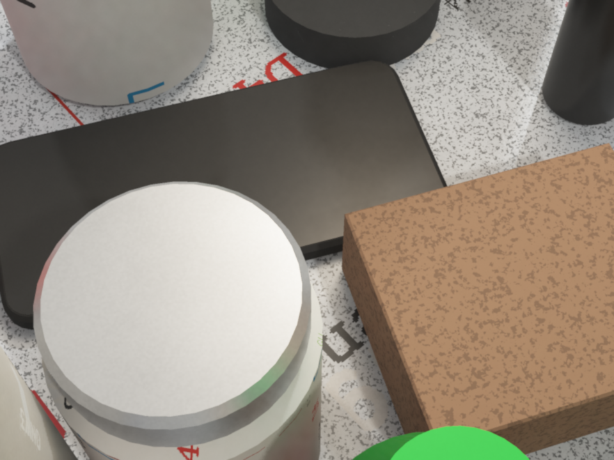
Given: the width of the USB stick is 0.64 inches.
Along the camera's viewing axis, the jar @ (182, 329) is 8 inches out.
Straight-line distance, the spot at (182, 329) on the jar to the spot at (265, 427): 1 inch.
